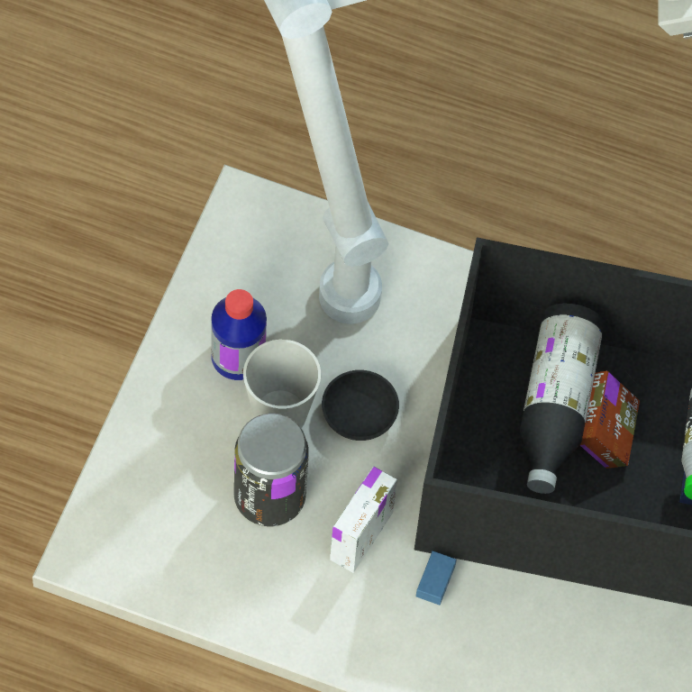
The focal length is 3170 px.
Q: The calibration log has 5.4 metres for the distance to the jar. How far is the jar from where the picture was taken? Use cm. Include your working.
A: Distance ≈ 540.0 cm (as stated)
There's nothing to calculate: the depth is 540.0 cm.
